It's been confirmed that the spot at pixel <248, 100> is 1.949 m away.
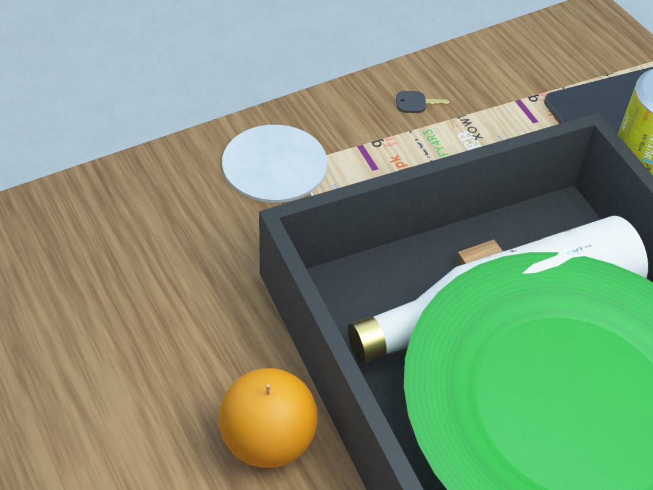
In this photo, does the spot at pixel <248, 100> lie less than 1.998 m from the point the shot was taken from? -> Yes.
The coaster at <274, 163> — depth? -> Depth: 0.827 m.
